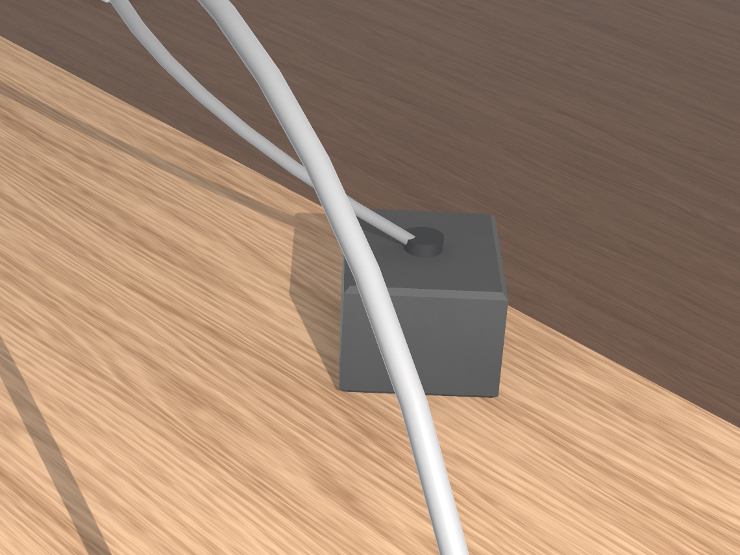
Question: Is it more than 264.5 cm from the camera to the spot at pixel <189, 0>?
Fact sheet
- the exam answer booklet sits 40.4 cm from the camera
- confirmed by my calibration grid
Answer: yes

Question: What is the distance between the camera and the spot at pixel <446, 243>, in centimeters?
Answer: The camera sees the spot at pixel <446, 243> at a depth of 60.4 cm.

